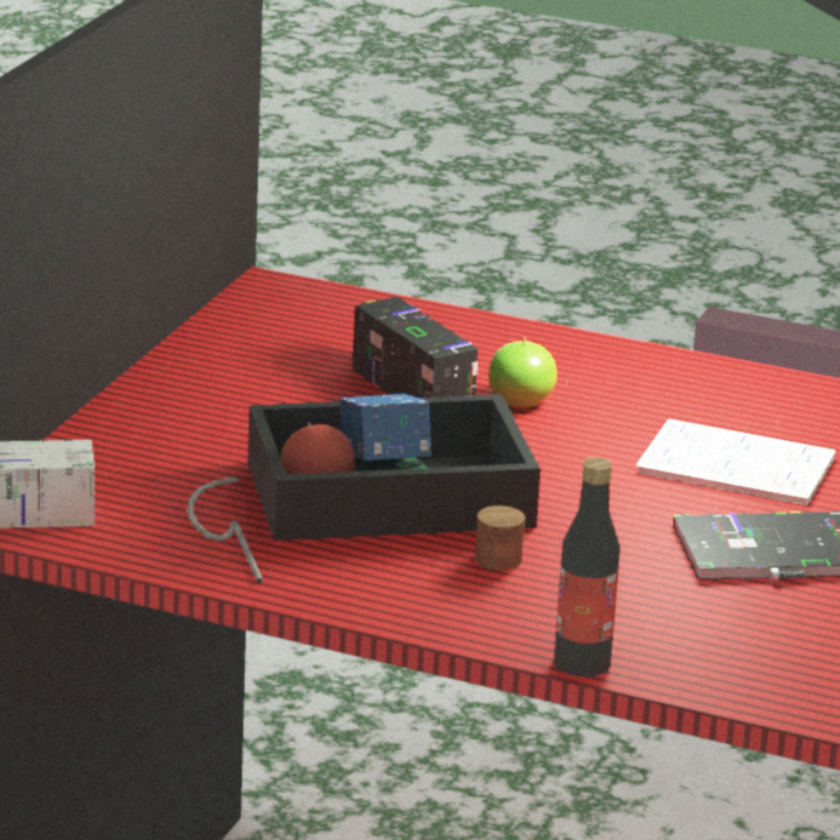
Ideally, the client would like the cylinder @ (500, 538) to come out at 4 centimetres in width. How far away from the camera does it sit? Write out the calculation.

Actual size ≈ 5.0 cm
Edge pixels: (477, 536), (523, 539)
Size in the image = √((523 - 477)² + (539 - 536)²) = 46 px
Focal length ≈ 3220 px
Distance = focal length × actual size / size in the image = 3220 × 5.0 / 46 = 350.0 cm
